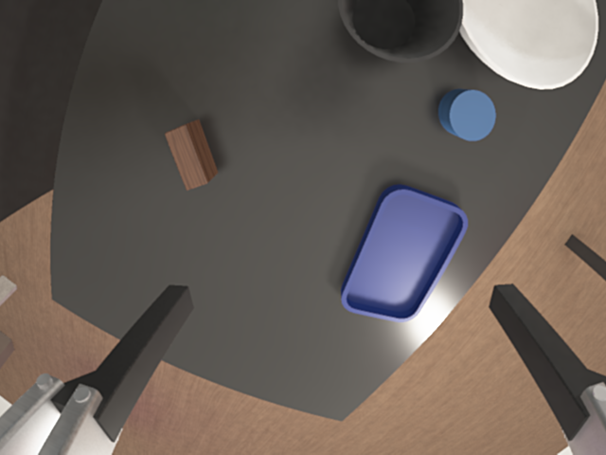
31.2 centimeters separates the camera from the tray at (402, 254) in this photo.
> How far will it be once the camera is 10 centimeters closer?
21.2 centimeters
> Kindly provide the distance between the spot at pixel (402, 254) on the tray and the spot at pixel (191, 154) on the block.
21.7 centimeters
